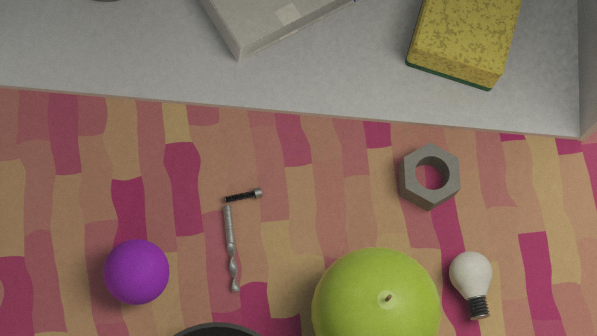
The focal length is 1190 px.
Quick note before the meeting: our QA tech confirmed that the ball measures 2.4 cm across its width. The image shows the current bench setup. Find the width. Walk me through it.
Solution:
Physical size = 2.4 cm (given)
Answer: 2.4 cm
